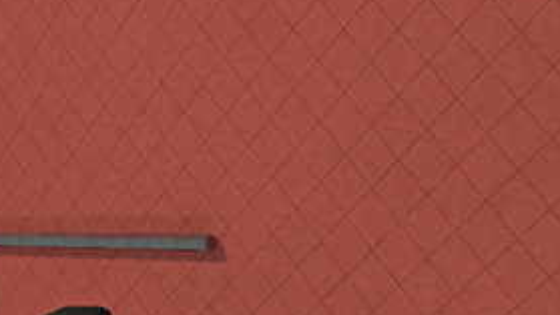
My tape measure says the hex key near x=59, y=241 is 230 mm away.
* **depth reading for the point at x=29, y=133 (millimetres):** 237
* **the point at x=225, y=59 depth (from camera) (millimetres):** 196
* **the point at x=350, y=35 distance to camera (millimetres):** 177
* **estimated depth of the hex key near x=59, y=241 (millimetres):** 230
